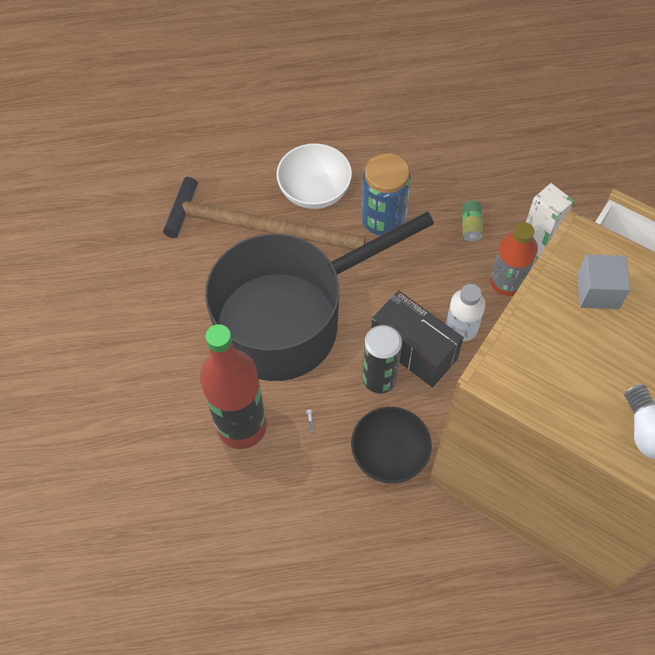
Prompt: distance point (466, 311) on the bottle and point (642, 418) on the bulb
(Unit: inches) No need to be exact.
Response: My estimate is 17 inches.

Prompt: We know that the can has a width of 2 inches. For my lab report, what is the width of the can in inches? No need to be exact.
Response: Based on your figure, 2 inches.

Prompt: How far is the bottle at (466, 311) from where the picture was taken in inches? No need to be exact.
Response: Depth: 53 inches.

